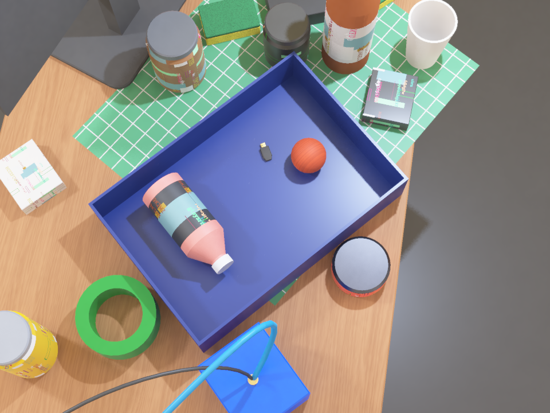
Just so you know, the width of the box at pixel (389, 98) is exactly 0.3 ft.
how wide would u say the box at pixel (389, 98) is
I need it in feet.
0.3 ft
